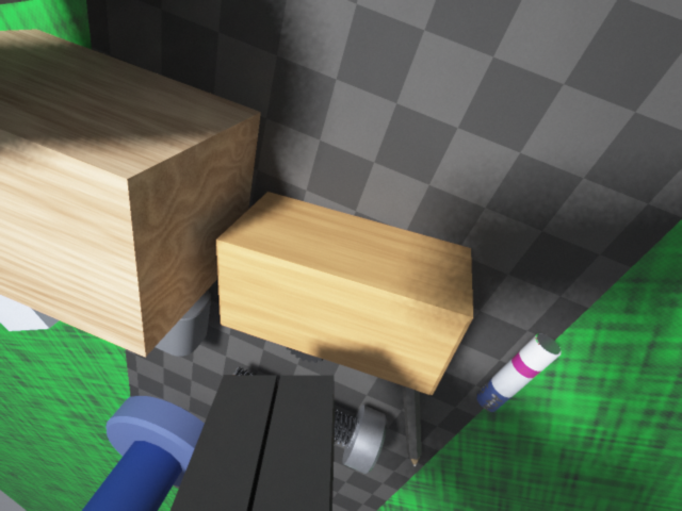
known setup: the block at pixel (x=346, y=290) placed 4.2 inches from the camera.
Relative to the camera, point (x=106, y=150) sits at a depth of 3.2 inches.
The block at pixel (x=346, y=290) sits 4.2 inches from the camera.
